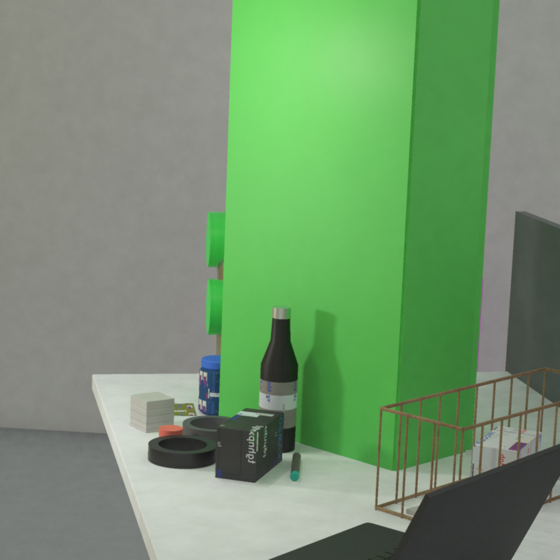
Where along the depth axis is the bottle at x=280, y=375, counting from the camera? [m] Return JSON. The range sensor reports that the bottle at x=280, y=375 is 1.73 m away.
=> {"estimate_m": 1.73}
